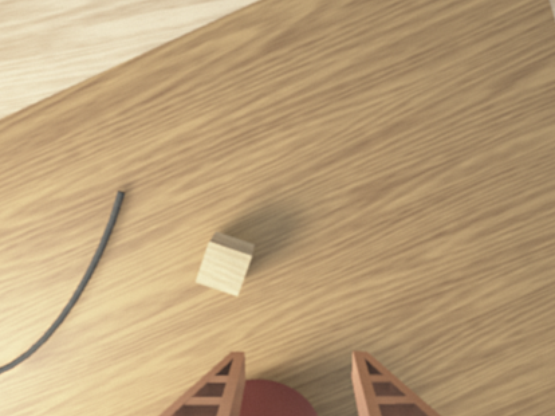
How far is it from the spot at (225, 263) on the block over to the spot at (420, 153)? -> 15.7cm
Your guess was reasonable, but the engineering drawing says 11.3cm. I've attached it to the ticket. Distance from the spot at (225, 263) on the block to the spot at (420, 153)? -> 11.3cm
